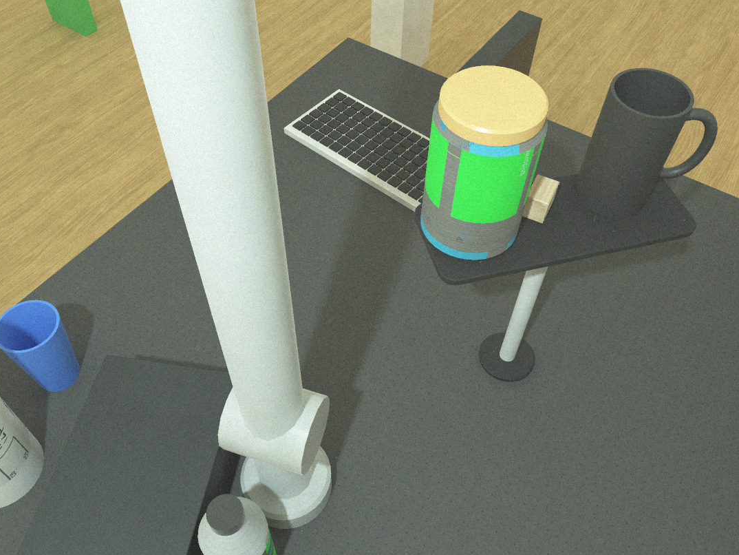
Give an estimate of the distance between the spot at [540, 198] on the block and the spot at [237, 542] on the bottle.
About 39.1 centimetres apart.
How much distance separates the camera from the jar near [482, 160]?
The camera is 49.6 centimetres from the jar near [482, 160].
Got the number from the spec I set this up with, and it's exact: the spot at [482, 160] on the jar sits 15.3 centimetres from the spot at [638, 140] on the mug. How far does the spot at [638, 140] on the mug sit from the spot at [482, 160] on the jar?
Based on your figure, 15.3 centimetres.
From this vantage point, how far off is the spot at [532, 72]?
Depth: 237 centimetres.
